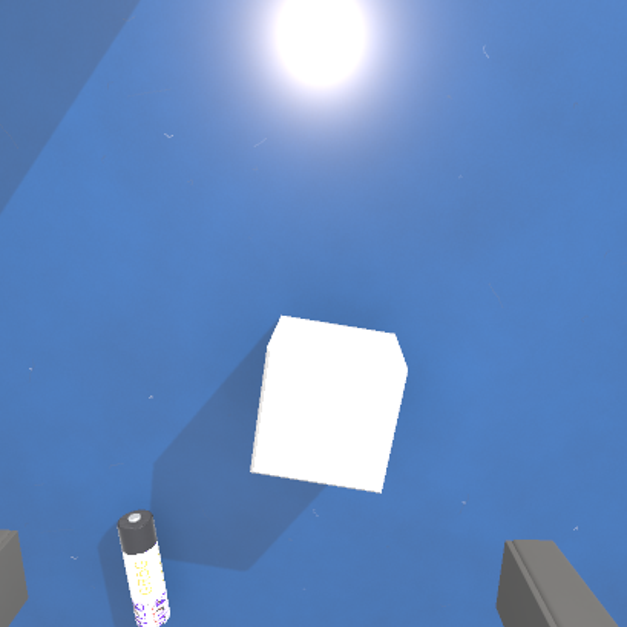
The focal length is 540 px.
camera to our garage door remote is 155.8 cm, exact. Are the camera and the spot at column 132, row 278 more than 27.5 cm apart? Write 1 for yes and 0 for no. 0
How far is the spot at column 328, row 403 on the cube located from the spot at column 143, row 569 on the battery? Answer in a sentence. In the real scene, the spot at column 328, row 403 on the cube and the spot at column 143, row 569 on the battery are separated by 12 cm, point to point.
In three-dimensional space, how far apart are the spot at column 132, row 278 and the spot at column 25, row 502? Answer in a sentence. Measured in 3D, the distance from the spot at column 132, row 278 to the spot at column 25, row 502 is 11.2 cm.
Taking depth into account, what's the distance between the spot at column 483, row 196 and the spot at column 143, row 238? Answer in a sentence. From the spot at column 483, row 196 to the spot at column 143, row 238 it is 12.3 cm.
